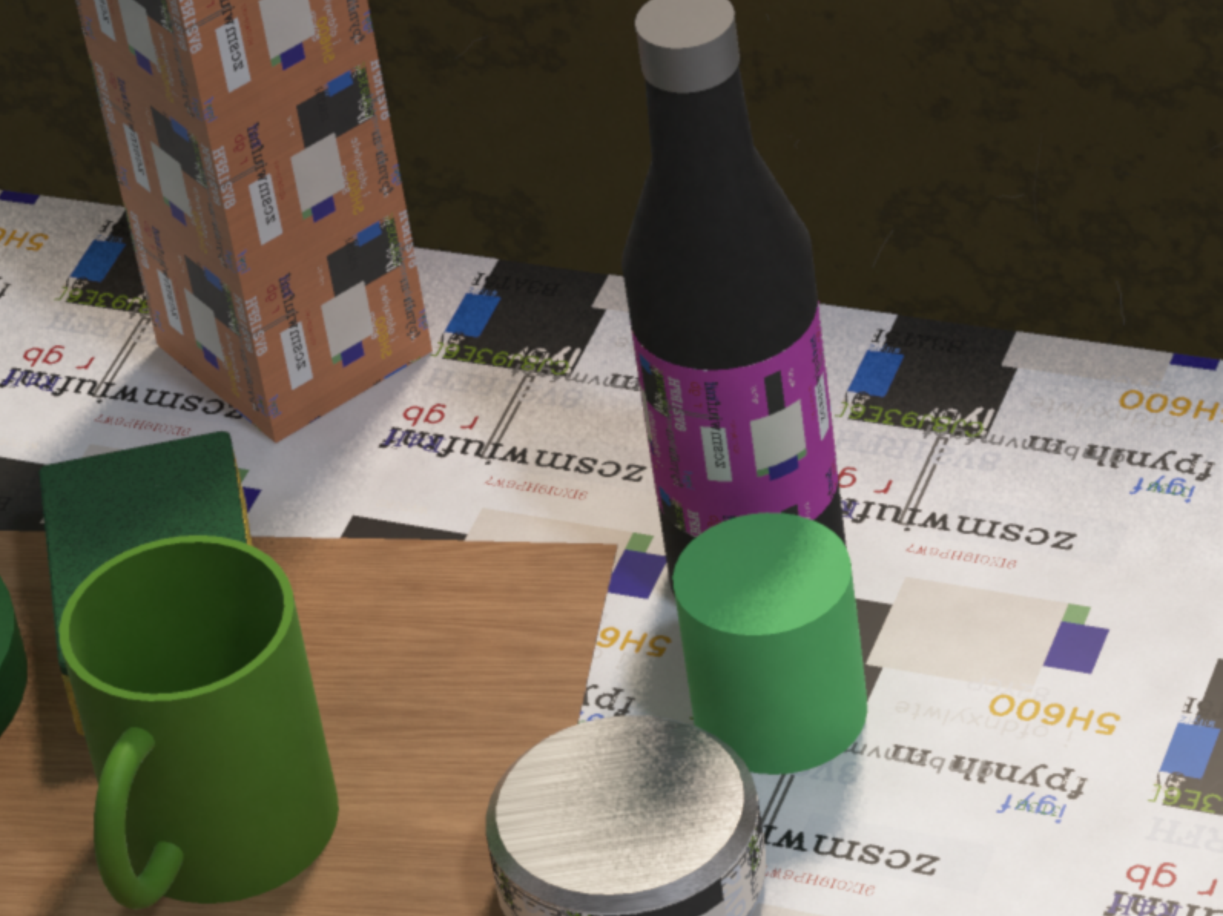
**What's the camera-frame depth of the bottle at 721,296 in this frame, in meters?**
1.5 metres

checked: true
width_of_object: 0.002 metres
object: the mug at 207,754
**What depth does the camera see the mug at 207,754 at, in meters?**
1.5 metres

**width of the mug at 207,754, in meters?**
That 0.002 metres doesn't fit this picture. I'd estimate 0.07 metres.

